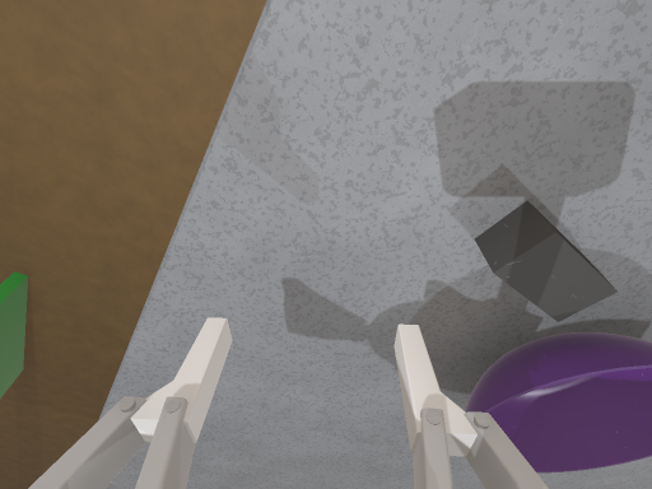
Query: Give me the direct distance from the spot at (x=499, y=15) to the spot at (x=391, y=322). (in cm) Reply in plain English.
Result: My estimate is 17.4 cm.
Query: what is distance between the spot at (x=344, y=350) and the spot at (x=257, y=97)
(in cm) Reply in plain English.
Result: They're about 18.4 cm apart.
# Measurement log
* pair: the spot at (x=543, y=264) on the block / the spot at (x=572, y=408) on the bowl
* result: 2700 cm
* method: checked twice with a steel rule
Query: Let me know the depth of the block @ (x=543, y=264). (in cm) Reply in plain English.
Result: 15.4 cm from the camera.
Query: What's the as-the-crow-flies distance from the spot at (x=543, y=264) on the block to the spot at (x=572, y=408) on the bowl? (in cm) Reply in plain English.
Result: About 20 cm, going by the photo. Is 2700 cm a typo?
